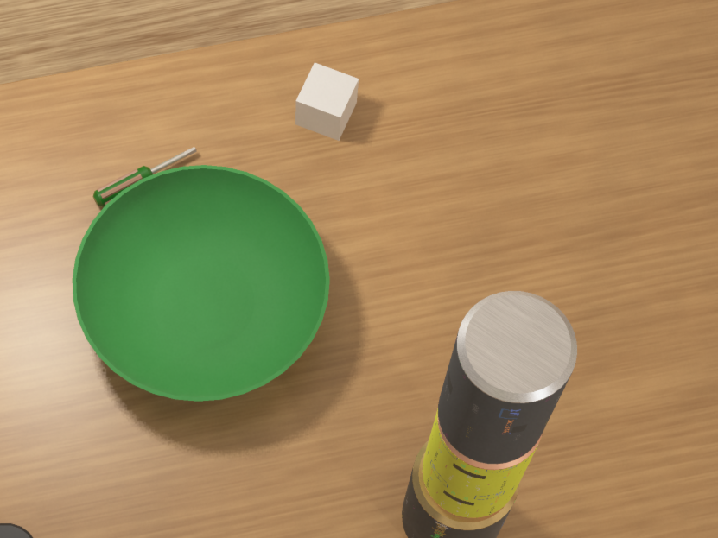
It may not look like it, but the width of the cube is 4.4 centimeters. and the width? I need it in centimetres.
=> 4.4 centimeters
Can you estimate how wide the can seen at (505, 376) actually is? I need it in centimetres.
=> About 6.4 centimeters
